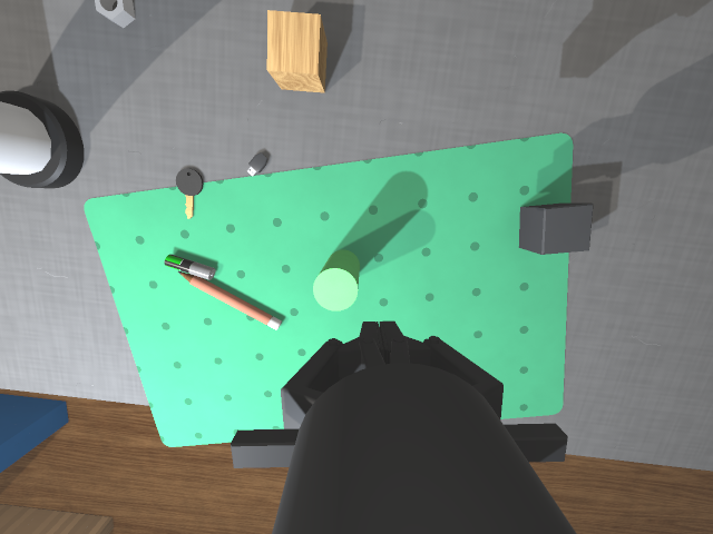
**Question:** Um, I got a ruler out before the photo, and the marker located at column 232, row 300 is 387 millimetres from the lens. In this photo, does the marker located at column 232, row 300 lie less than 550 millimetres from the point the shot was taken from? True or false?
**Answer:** True.

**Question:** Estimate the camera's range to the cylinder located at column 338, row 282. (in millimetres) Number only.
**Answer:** 280

